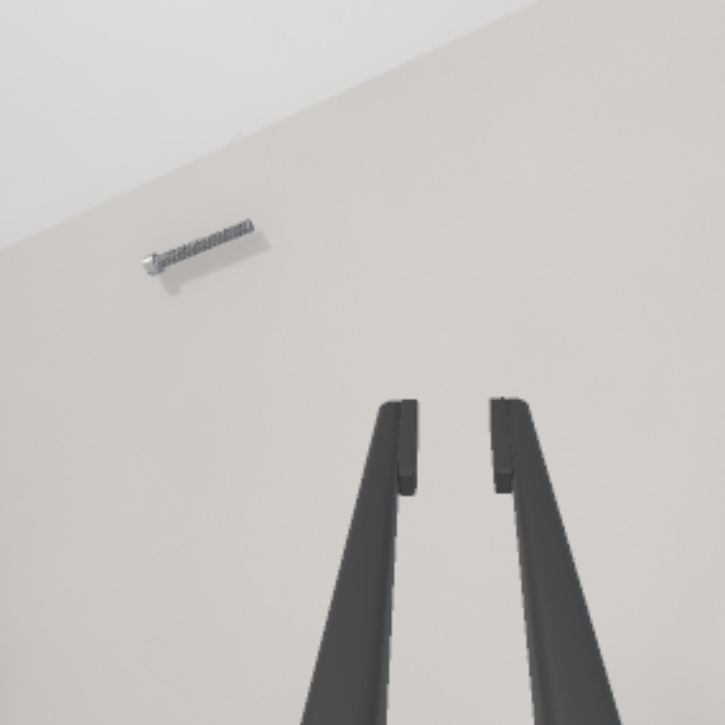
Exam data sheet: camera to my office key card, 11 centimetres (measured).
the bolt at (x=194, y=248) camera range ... 17 centimetres
